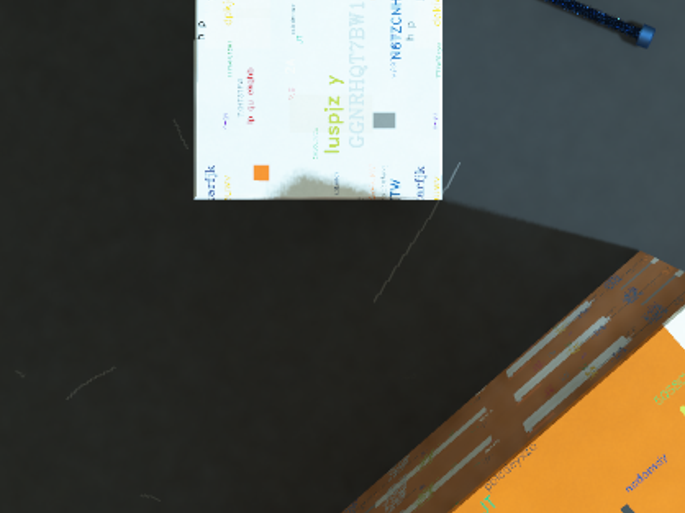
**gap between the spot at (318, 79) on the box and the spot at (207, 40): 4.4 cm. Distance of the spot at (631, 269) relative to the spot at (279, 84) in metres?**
0.256 meters

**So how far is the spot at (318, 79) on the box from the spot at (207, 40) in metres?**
0.044 meters

